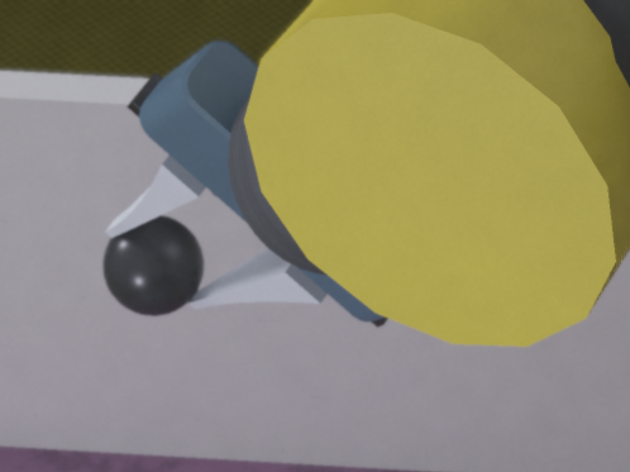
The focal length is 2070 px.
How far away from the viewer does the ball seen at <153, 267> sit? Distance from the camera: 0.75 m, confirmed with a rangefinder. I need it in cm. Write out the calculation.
Distance = 75.0 cm (as stated)
There's nothing to calculate: the depth is 75.0 cm.
